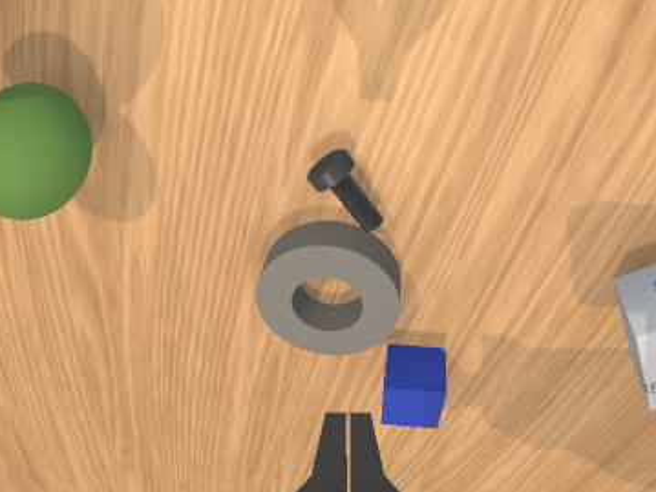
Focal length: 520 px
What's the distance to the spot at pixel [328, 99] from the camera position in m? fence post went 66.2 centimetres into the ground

Approx. 0.197 metres

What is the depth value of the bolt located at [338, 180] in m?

Approx. 0.196 metres

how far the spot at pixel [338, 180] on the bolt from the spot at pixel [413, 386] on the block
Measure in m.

Approx. 0.11 metres

